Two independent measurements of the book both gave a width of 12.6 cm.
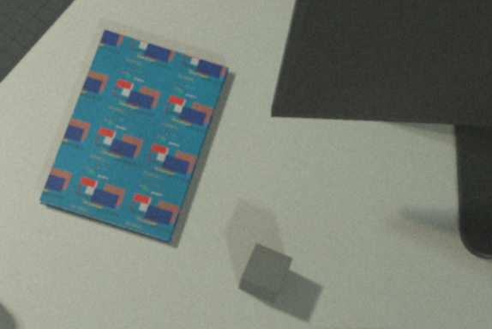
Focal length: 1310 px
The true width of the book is 12.6 cm.
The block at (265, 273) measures 3.5 cm across.
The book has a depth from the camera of 123 cm.
